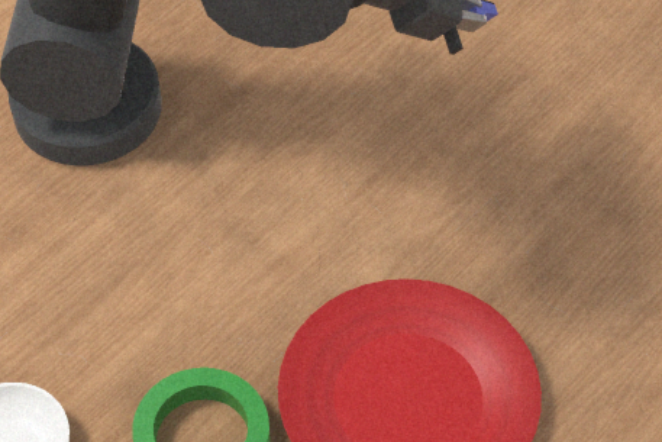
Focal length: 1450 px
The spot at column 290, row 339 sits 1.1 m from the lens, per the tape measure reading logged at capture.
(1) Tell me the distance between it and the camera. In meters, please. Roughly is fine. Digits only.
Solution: 1.1
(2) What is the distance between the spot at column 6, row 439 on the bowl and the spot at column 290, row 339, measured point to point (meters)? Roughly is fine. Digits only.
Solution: 0.22
